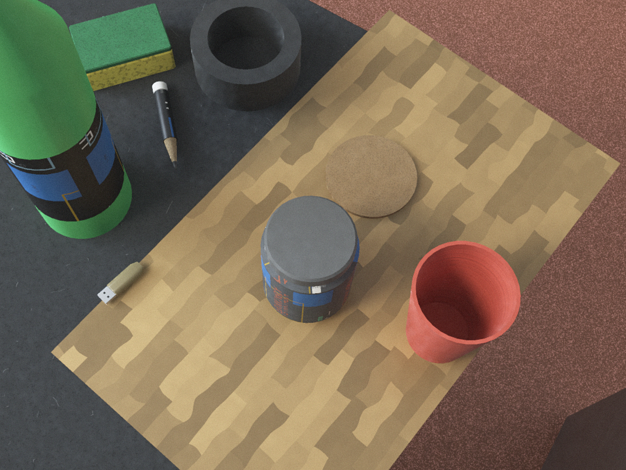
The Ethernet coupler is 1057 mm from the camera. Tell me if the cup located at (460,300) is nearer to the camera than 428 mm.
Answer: no
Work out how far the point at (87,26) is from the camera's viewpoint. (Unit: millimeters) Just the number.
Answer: 765
